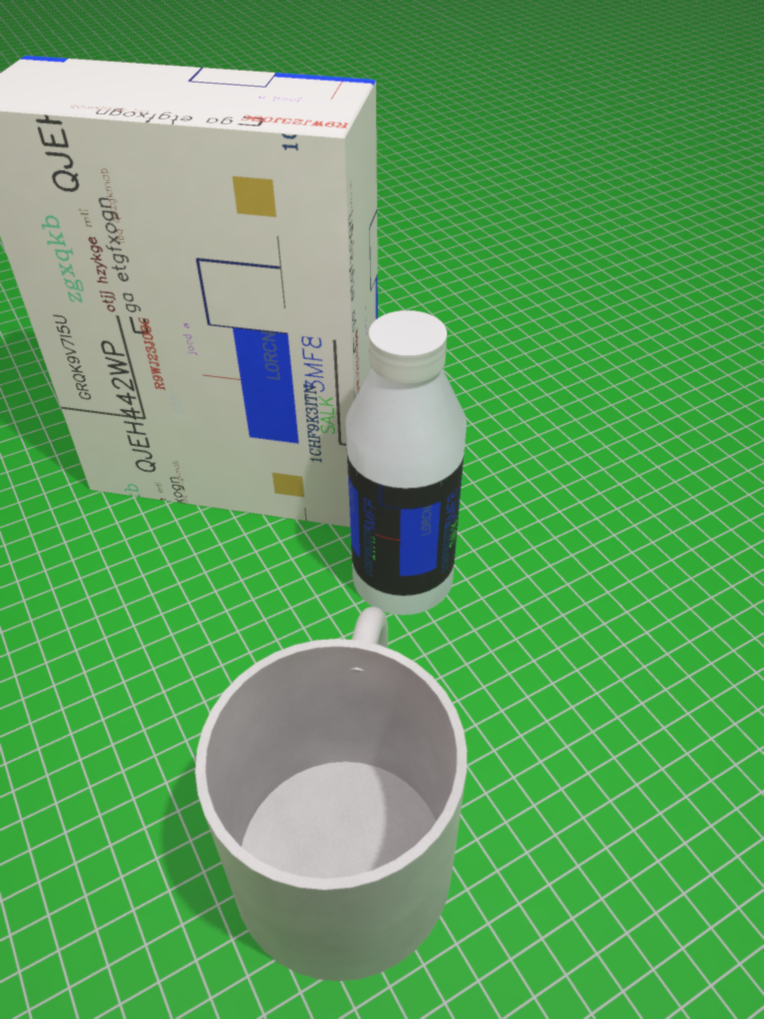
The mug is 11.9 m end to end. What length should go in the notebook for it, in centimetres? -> It looks closer to 11.9 centimetres, so I'd double-check that 11.9 m.
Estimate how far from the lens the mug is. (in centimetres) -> 34.4 centimetres.
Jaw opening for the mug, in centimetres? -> 8.3 centimetres.
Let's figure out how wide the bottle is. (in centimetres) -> 4.9 centimetres.
